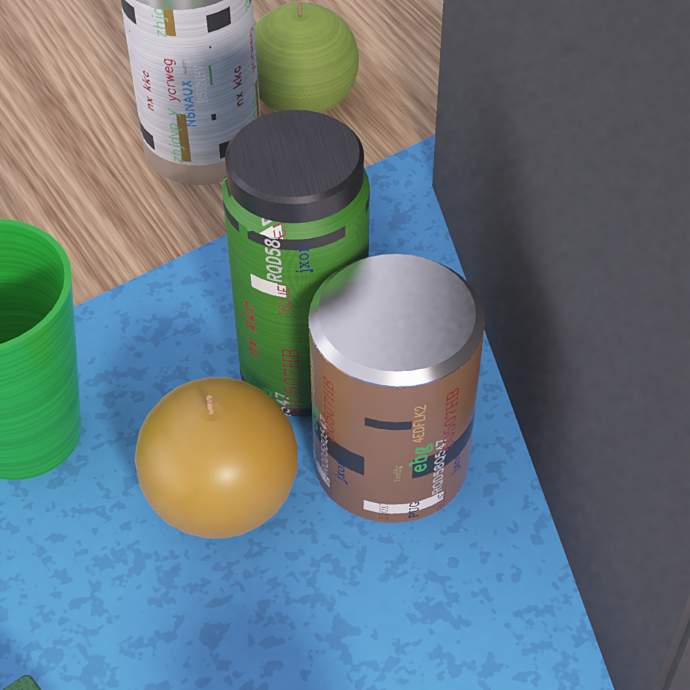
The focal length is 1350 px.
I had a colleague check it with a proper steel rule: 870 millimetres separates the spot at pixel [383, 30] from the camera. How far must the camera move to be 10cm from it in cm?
77cm
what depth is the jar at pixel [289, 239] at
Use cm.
Approximately 56.6cm
